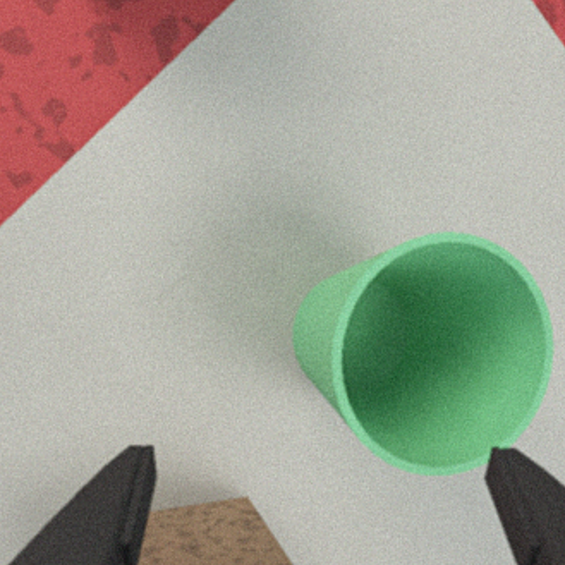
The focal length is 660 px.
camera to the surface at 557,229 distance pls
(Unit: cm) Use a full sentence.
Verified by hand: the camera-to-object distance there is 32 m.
It looks closer to 31.5 centimeters, so I'd double-check that 32 m.
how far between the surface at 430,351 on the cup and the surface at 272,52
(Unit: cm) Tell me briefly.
I get 13.8 centimeters.
